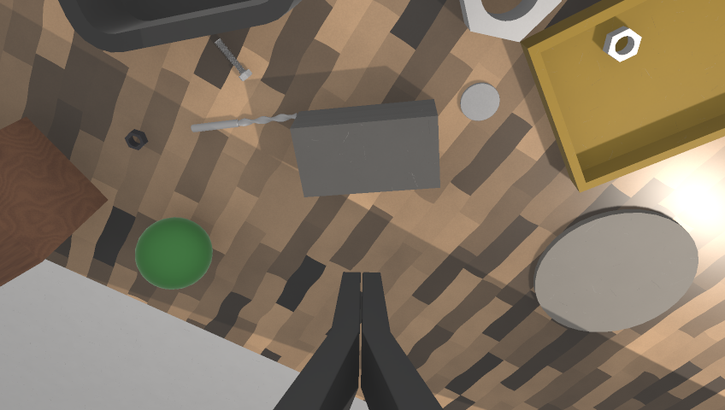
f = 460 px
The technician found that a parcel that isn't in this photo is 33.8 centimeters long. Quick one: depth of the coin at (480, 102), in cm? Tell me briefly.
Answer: Seen from the camera, the coin at (480, 102) lies at a depth of 23.4cm.
